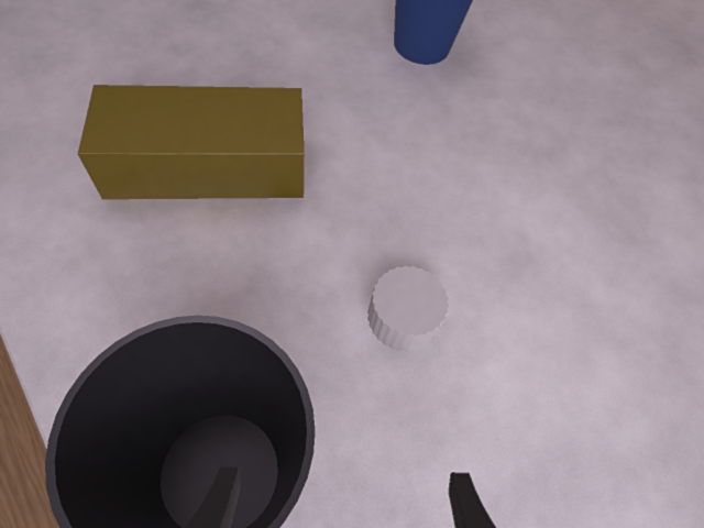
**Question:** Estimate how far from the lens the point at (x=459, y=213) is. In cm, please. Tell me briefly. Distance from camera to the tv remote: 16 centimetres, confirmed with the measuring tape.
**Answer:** About 36.8 centimetres from the camera.

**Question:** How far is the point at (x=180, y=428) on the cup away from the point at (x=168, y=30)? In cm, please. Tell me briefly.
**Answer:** Approximately 32.7 centimetres.

